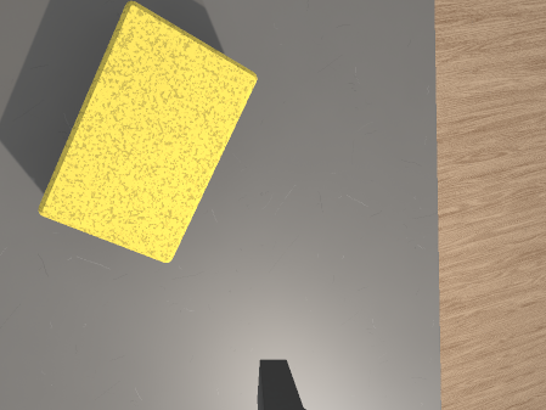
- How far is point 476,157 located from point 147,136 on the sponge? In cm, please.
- roughly 135.6 cm
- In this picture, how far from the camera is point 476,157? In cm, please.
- roughly 138.8 cm
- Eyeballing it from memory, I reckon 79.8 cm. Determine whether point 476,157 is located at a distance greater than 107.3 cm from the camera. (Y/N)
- Y
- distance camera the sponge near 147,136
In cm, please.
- roughly 19.6 cm
